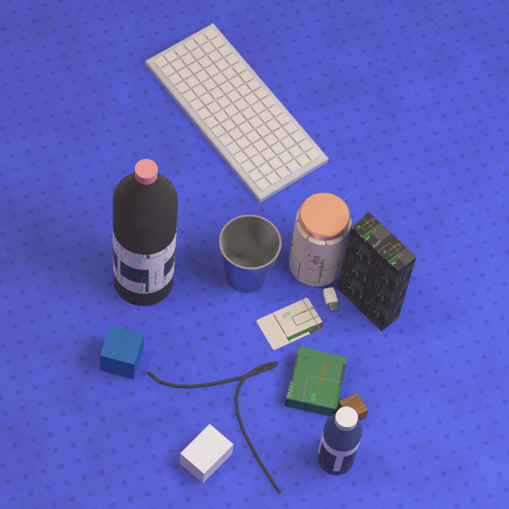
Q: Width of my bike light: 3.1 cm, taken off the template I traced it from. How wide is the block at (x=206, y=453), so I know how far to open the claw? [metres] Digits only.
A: 0.07
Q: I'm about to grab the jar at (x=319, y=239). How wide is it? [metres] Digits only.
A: 0.08
